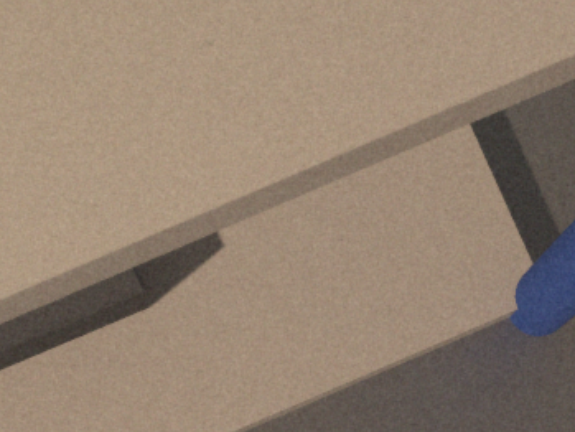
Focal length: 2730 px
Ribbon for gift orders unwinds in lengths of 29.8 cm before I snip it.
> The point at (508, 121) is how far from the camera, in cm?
57.6 cm
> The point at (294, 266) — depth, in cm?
55.4 cm
